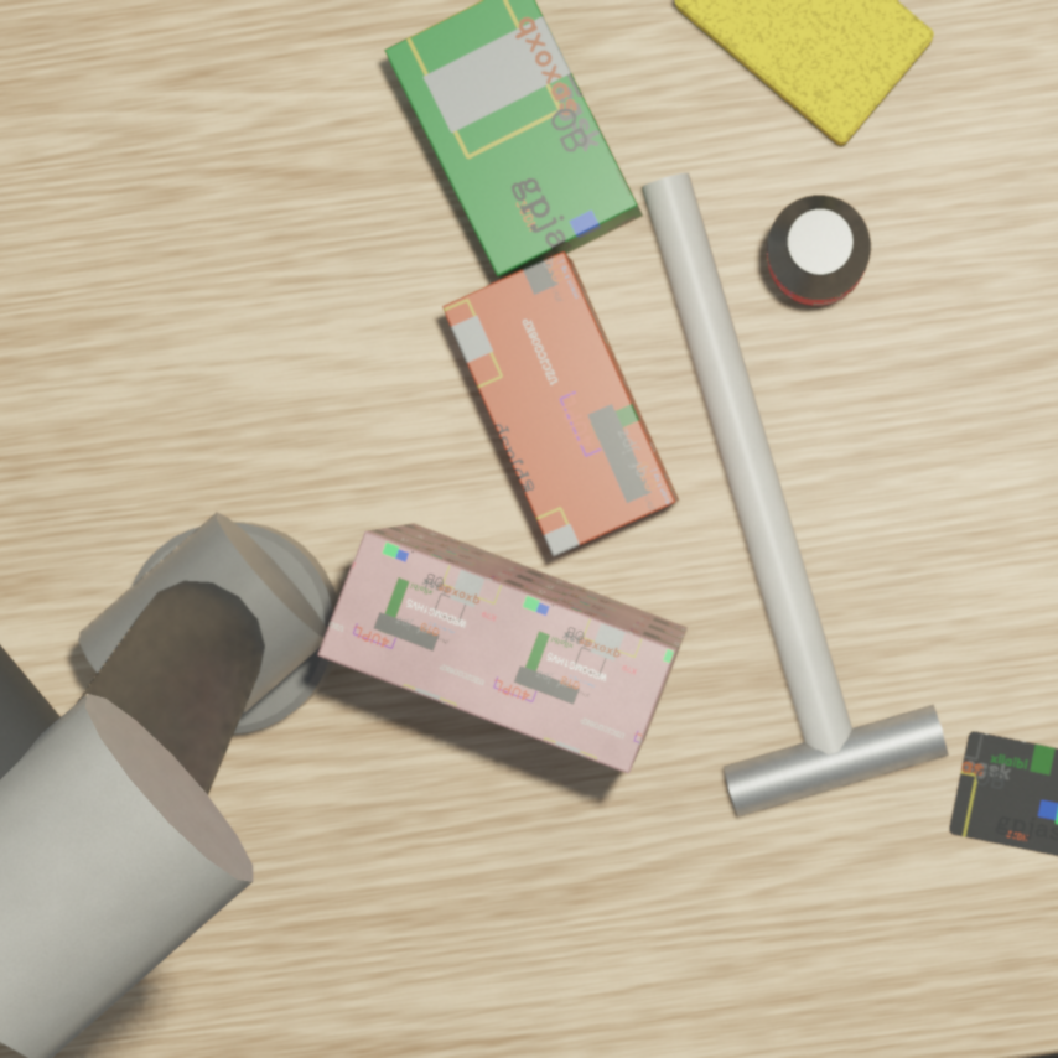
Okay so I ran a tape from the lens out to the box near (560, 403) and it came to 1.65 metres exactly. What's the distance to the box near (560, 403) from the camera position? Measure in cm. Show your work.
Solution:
Distance ≈ 165.0 cm (from the question)
So the depth is 165.0 cm.
